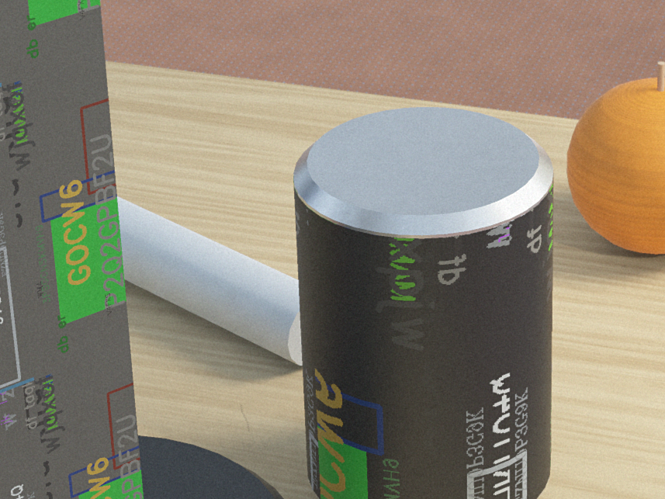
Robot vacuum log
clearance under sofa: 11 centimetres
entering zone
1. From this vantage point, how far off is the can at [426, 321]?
70.9 centimetres
